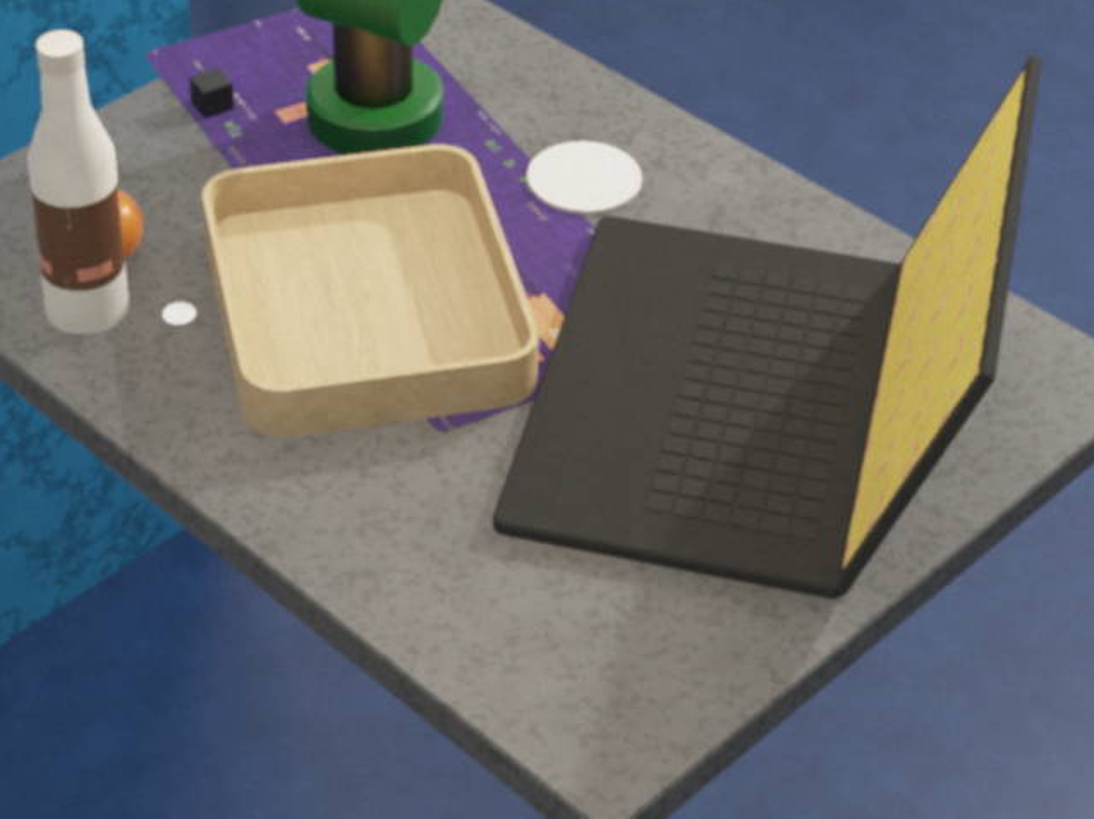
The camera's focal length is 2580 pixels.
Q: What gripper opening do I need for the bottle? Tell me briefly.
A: The bottle: about 0.06 m.
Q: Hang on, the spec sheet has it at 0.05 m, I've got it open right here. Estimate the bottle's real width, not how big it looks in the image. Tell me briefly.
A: 0.05 m, going by the figure you gave.
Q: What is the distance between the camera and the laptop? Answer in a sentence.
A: It's 1.55 m away.
